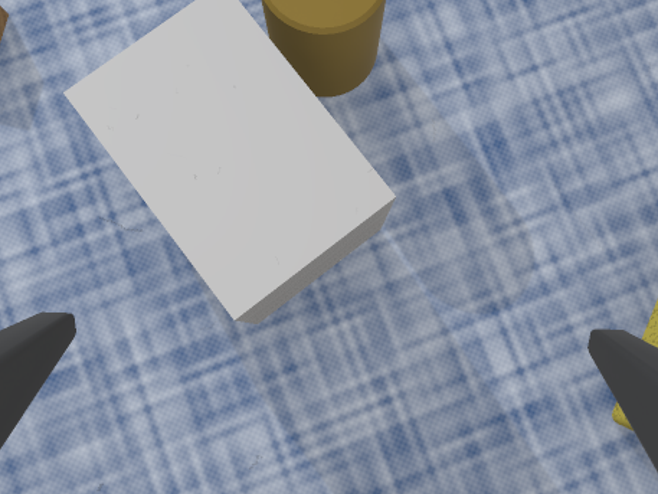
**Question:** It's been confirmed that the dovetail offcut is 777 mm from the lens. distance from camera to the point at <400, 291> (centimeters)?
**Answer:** Relative to the camera, the point at <400, 291> sits at a depth of 22.7 cm.

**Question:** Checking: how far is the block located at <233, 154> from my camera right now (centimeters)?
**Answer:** The scene depth at the block located at <233, 154> is 17.8 cm.

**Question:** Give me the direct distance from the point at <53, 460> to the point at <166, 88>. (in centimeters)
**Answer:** Between the point at <53, 460> and the point at <166, 88>, the distance is 13.8 cm.

